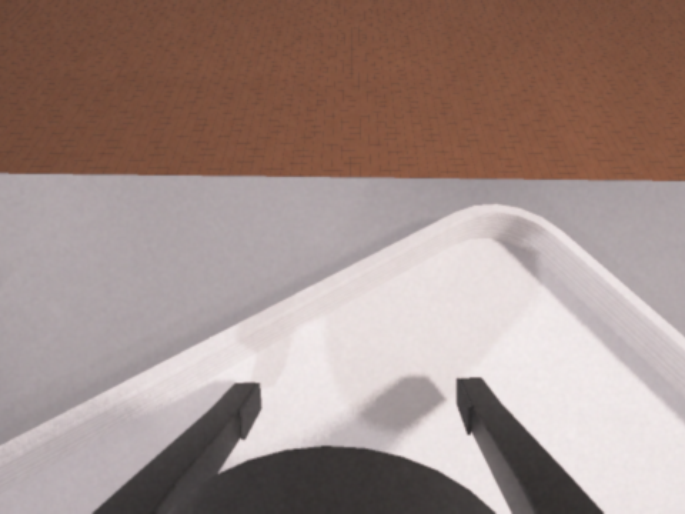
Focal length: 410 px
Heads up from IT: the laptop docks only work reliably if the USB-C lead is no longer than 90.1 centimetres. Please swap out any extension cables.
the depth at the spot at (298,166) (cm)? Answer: About 137.6 centimetres
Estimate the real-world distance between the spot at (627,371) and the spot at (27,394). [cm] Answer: About 25.9 centimetres
